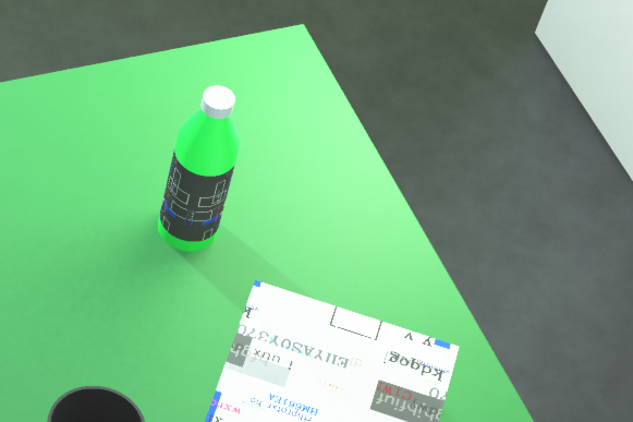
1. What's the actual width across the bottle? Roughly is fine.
It measures about 6 cm.
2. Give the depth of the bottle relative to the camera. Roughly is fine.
The depth is 197 cm.
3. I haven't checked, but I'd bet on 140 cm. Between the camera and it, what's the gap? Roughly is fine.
Depth: 197 cm.
